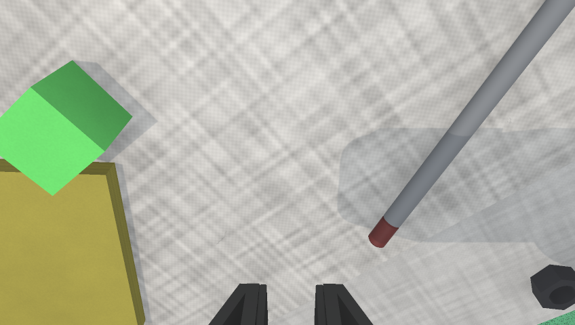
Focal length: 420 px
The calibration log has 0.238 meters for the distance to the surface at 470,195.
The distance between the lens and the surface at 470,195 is 0.238 meters.
